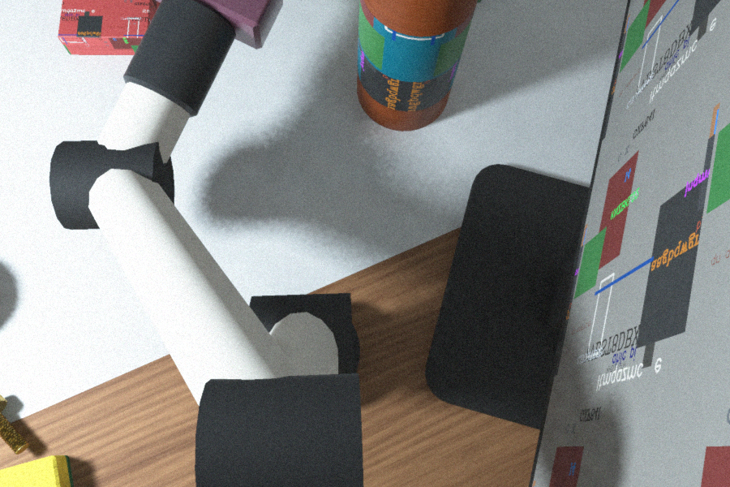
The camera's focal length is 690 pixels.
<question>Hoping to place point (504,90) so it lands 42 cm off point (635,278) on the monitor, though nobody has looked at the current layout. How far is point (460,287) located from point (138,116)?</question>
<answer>Approx. 29.3 cm</answer>
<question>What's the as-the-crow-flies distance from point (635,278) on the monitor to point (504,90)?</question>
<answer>Approx. 33 cm</answer>
